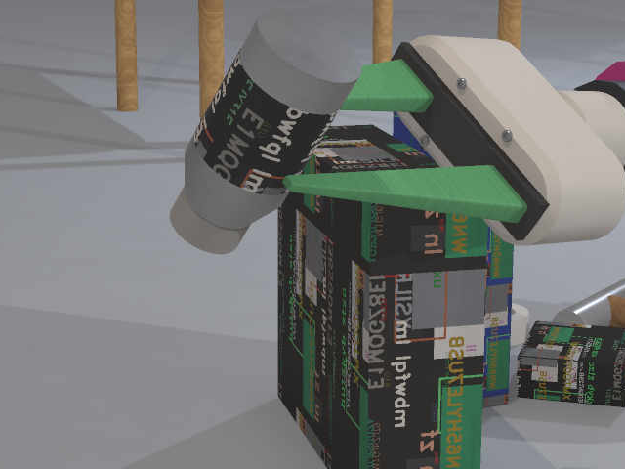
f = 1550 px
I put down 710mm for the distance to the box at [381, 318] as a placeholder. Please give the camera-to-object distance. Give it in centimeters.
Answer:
76.9 centimeters
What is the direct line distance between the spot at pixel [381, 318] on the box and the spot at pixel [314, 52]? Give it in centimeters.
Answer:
23.7 centimeters
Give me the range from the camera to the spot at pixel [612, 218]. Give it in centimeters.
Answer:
67.2 centimeters
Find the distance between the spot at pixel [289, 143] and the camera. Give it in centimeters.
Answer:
56.4 centimeters
